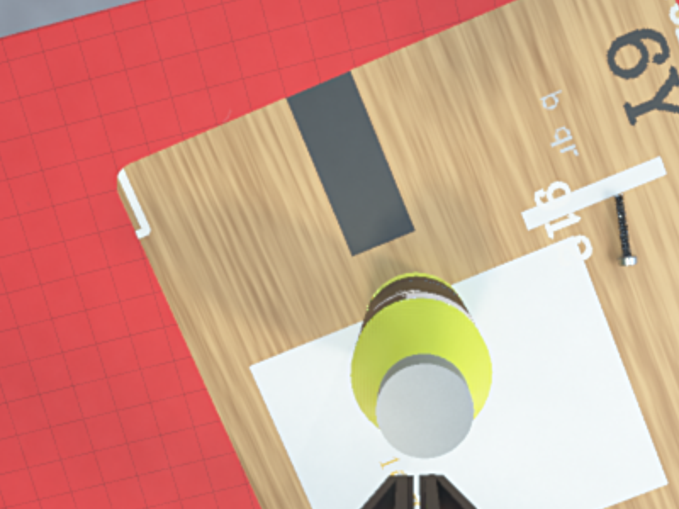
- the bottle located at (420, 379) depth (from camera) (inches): 7.8
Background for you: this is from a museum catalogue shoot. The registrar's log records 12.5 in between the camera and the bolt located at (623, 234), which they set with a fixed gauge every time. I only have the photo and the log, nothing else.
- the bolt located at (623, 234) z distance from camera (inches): 12.5
